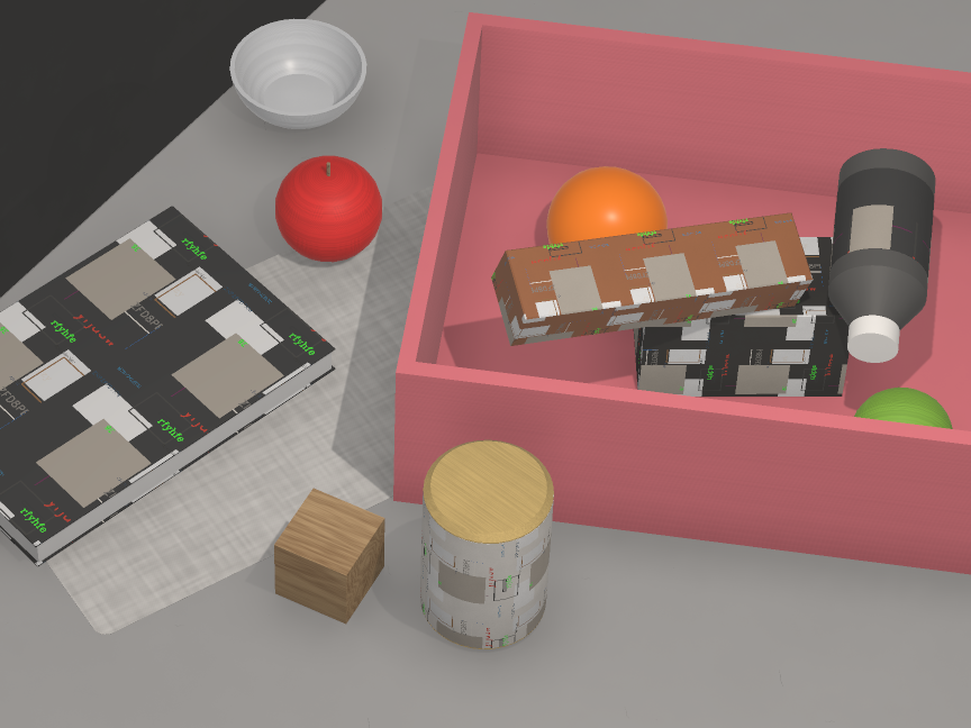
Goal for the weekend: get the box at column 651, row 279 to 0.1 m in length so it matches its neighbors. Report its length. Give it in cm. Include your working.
Distance from the camera ≈ 215.0 cm
Edges: (496, 299), (805, 256)
Apparent span = sqrt((805 - 496)^2 + (299 - 256)^2) = 312 px
Focal length ≈ 3640 px
True span = distance from the camera * apparent span / focal length = 215.0 * 312 / 3640 = 18.4 cm
